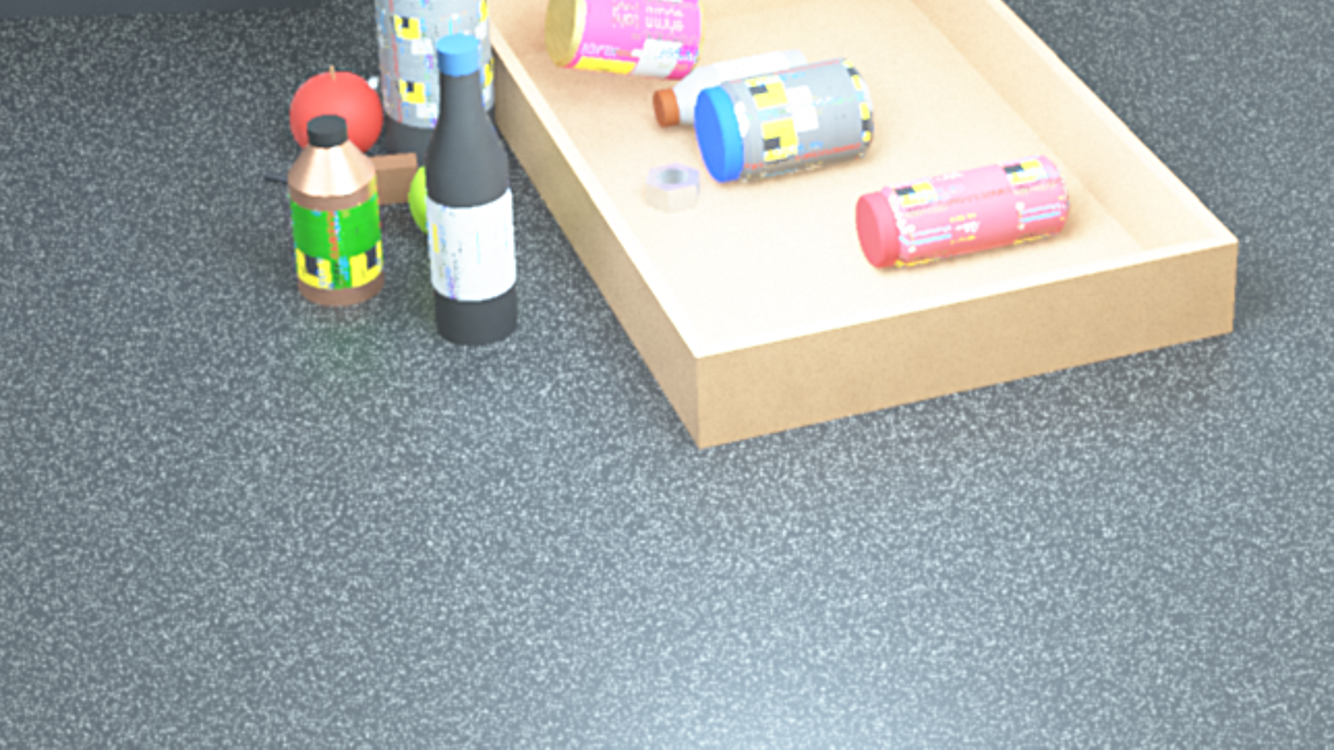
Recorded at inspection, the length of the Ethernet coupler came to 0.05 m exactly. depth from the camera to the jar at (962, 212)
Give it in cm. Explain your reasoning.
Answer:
Actual size ≈ 15.8 cm
Edge pixels: (856, 233), (1067, 190)
Apparent size = √((1067 − 856)² + (233 − 190)²) = 215 px
Focal length ≈ 3260 px
Distance from the camera = focal length × actual size ÷ apparent size = 3260 × 15.8 ÷ 215 = 239.6 cm
